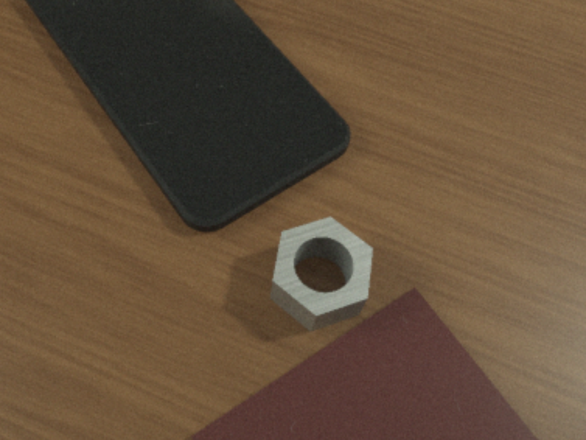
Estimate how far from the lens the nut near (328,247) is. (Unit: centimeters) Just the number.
23.6

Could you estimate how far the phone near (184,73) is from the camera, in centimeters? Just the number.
26.8

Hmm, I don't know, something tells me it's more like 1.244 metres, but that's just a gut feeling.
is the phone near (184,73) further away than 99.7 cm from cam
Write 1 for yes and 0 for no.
0

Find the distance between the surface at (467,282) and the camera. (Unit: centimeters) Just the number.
24.5

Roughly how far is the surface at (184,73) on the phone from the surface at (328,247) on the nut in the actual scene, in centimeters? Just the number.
9.7

